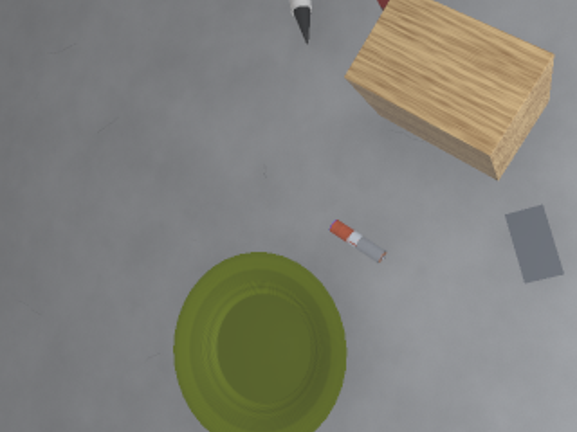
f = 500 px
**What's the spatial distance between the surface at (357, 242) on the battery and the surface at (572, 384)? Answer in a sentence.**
That's roughly 16.4 cm.

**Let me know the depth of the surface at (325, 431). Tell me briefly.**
Around 35.5 cm.

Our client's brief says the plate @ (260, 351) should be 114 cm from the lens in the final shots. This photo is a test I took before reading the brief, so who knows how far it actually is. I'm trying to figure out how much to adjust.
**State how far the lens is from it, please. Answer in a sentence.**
I'd say 38.1 cm.

